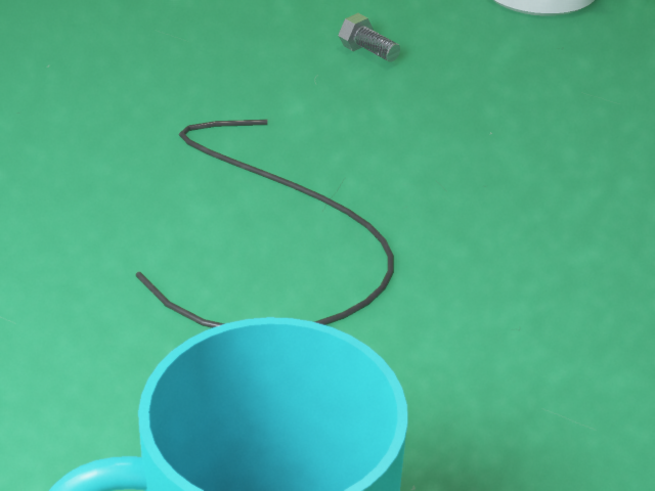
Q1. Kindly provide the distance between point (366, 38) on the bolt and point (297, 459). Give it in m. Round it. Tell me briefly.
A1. From point (366, 38) on the bolt to point (297, 459) it is 0.35 m.

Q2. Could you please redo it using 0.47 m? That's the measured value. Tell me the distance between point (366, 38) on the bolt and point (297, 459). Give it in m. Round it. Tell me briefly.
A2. The distance from point (366, 38) on the bolt to point (297, 459) is 0.47 m.

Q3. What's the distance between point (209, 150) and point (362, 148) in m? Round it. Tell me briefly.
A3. Between point (209, 150) and point (362, 148), the distance is 0.11 m.

